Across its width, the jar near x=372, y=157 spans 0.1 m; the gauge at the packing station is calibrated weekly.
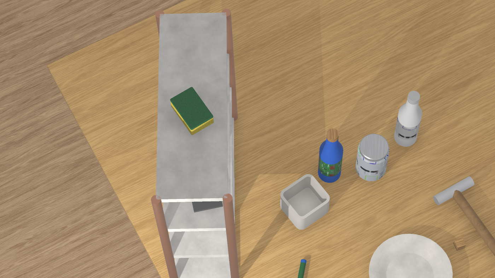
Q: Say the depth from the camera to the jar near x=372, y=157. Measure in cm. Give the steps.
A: True span = 10.0 cm (given)
Edges: (357, 154), (387, 159)
Span in pixels = √((387 - 357)² + (159 - 154)²) = 30 px
Focal length ≈ 1230 px
Depth = focal length × true span / span in pixels = 1230 × 10.0 / 30 = 410.0 cm
